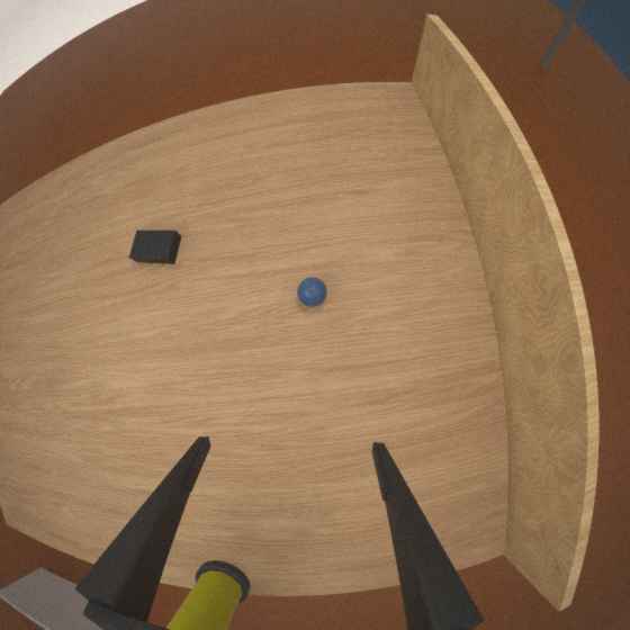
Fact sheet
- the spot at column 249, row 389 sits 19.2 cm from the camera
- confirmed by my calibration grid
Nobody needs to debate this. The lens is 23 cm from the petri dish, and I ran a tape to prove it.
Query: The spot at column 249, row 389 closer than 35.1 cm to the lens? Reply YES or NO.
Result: YES
